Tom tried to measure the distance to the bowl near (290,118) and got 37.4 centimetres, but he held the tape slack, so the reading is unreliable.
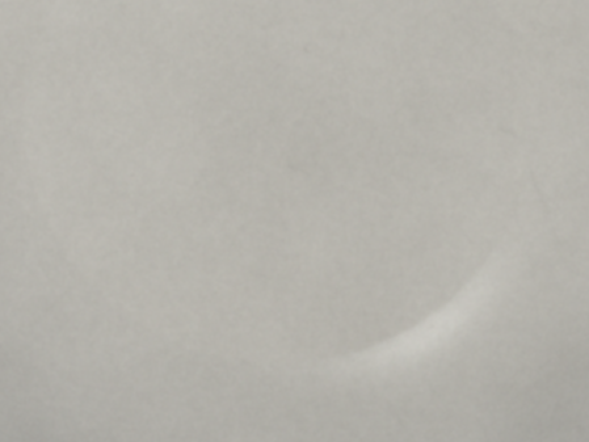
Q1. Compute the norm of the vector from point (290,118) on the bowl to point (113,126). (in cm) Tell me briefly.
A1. 2.3 centimetres or so.

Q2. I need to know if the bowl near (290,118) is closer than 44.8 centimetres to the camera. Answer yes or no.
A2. no

